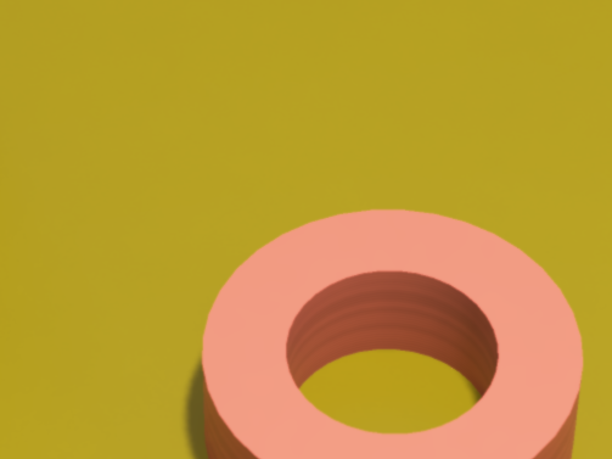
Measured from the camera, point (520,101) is 53.7 cm away.
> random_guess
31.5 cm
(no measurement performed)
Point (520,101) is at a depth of 53.7 cm.
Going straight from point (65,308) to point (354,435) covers 6.4 cm.
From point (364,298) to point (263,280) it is 1.7 cm.
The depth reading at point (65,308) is 50.6 cm.
